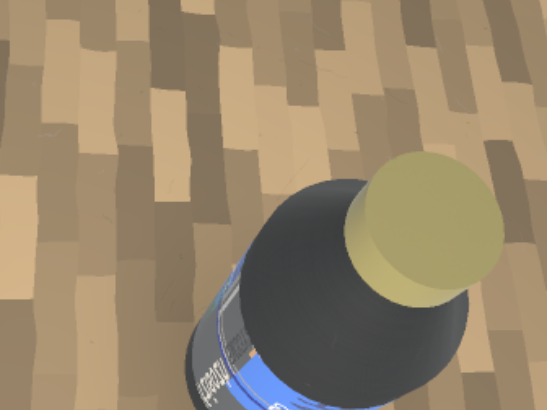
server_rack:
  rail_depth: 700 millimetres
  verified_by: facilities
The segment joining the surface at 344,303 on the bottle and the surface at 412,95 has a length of 192 millimetres.
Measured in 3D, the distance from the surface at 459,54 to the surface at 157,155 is 143 millimetres.
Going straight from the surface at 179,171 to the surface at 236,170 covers 22 millimetres.
